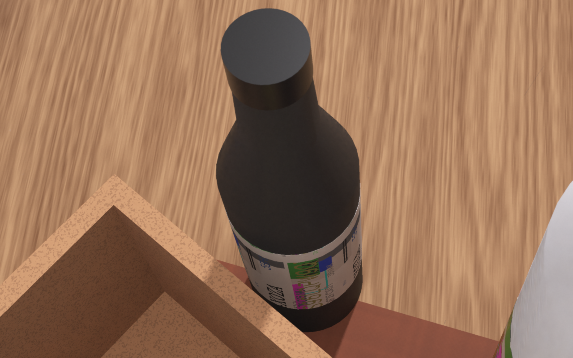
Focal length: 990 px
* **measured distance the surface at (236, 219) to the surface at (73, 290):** 9 cm
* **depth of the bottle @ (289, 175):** 38 cm
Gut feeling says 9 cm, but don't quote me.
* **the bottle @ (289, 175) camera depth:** 38 cm
